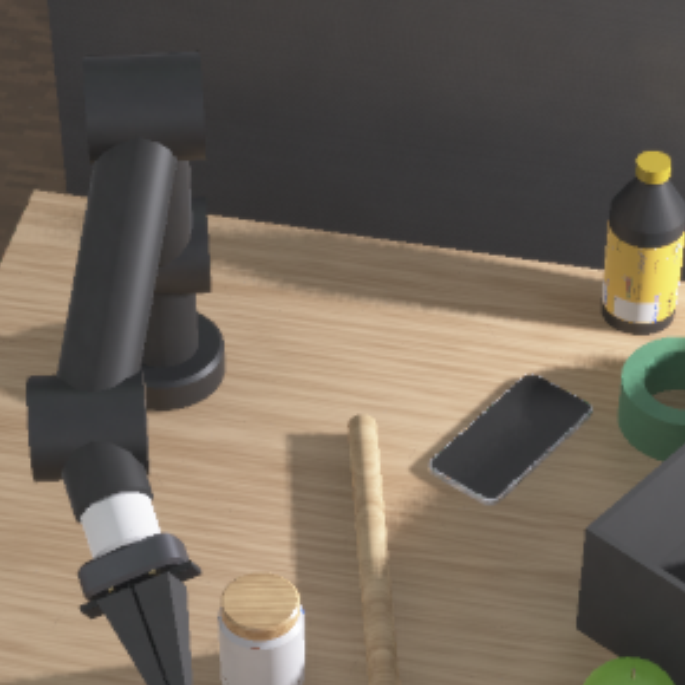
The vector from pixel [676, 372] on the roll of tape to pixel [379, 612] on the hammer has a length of 39 cm.
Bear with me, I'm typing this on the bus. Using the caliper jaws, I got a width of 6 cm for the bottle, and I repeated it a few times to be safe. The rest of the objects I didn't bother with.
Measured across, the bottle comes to 6 cm.
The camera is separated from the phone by 212 cm.
